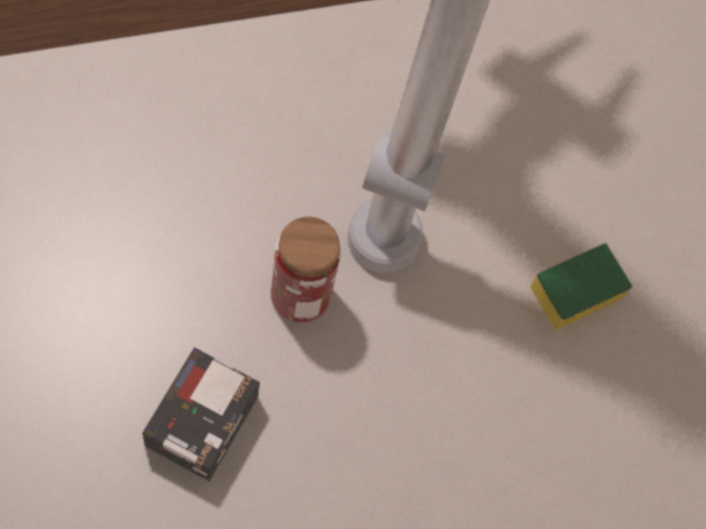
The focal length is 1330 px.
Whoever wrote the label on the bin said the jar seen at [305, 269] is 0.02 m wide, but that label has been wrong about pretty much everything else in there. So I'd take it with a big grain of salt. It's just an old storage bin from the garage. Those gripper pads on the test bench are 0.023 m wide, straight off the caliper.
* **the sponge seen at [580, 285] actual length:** 0.1 m
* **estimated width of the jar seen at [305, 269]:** 0.06 m
